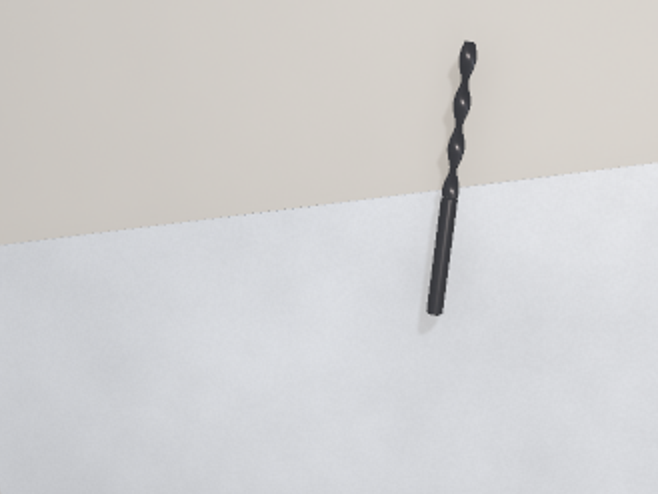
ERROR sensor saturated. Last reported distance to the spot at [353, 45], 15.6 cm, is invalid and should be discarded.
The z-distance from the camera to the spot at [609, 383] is 16 cm.
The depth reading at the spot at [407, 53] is 15.7 cm.
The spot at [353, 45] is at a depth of 15.9 cm.
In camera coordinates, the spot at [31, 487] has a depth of 19.4 cm.
